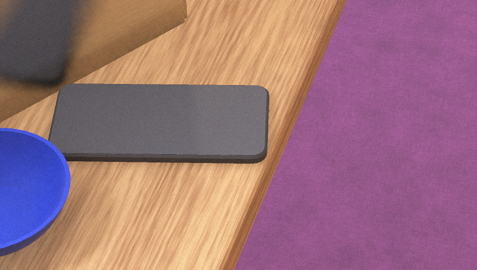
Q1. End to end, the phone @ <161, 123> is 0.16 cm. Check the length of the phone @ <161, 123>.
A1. Roughly 0.158 m. The 0.16 cm figure must have the wrong number or unit.

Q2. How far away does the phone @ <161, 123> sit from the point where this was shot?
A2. Roughly 0.894 m from the viewpoint.

